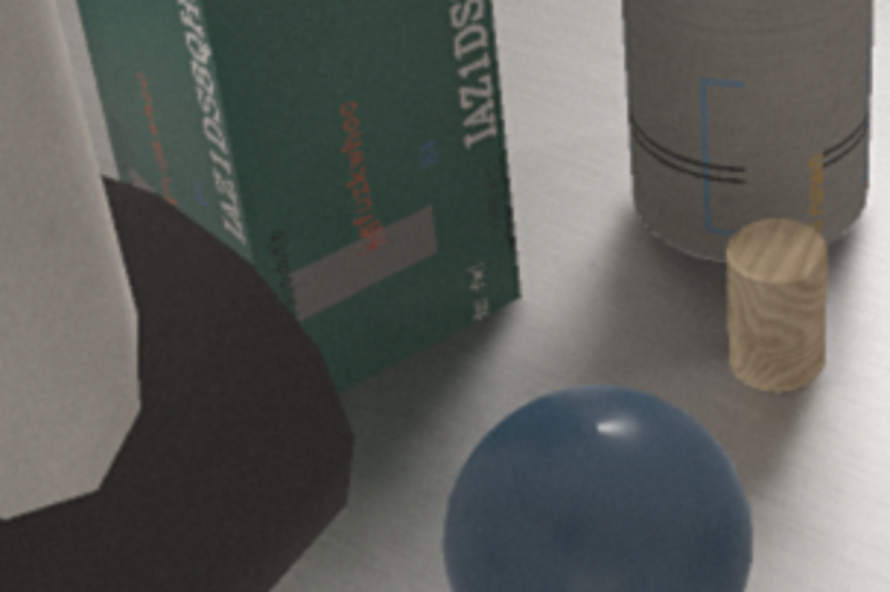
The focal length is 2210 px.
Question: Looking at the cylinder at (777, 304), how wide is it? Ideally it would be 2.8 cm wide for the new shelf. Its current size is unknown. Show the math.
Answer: Depth ≈ 54.4 cm
Opposite edges: (730, 304), (824, 304)
Span in pixels = 824 - 730 = 94 px
Physical span = depth * span in pixels / focal length = 54.4 * 94 / 2210 = 2.3 cm
